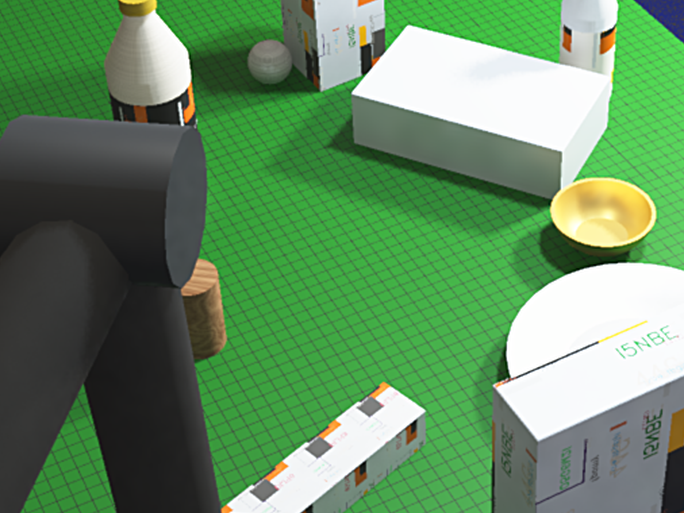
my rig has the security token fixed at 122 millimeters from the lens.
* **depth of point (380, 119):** 1483 millimeters.
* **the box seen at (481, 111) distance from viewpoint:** 1450 millimeters.
